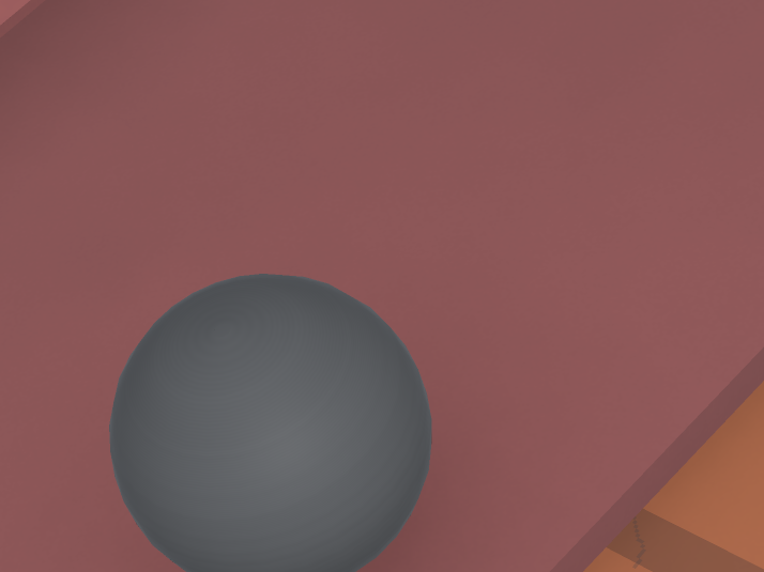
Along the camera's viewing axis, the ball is 255 millimeters out.
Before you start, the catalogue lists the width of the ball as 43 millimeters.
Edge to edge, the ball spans 43 millimeters.
